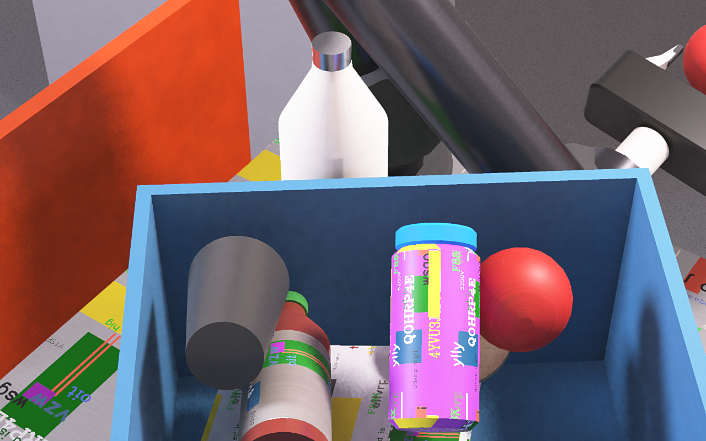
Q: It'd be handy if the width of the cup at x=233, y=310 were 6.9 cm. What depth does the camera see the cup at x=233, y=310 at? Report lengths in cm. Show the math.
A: Physical size ≈ 6.7 cm
Endpoints: (188, 298), (275, 327)
Size in pixels = √((275 - 188)² + (327 - 298)²) = 92 px
Focal length ≈ 1370 px
Distance = focal length · physical size / size in pixels = 1370 · 6.7 / 92 = 99.8 cm
